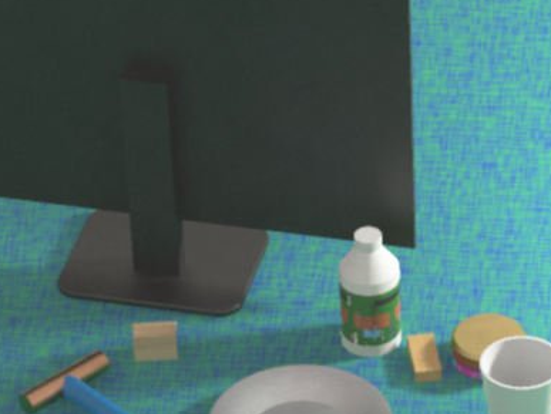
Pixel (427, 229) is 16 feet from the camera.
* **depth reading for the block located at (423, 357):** 15.3 feet
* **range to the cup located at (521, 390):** 14.7 feet
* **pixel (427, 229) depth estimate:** 16 feet
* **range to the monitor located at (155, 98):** 15.3 feet
